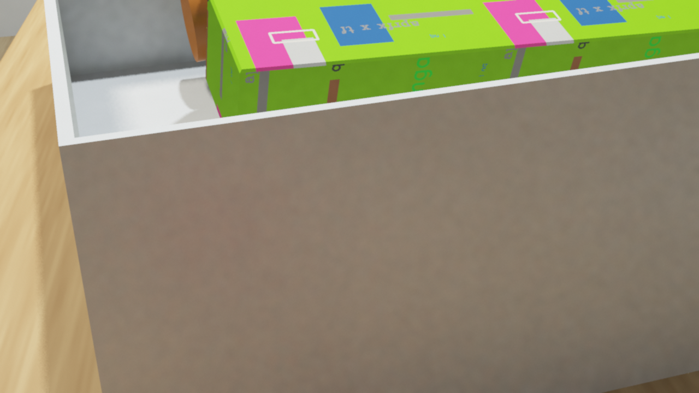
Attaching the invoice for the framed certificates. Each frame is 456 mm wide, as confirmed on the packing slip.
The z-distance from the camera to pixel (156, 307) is 276 mm.
